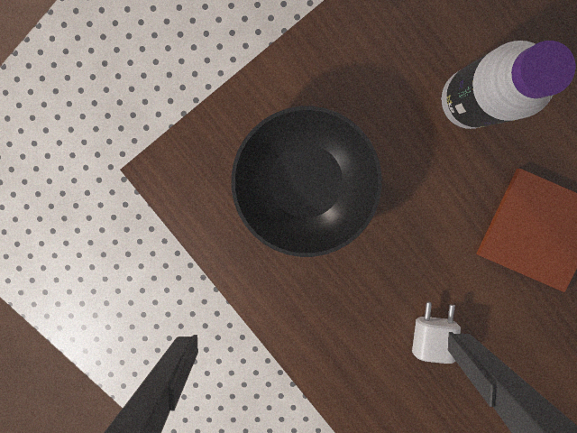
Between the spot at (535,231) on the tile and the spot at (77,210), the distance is 38 cm.
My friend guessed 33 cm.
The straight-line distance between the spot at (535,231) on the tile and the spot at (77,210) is 38 cm.
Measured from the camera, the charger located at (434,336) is 40.8 cm away.
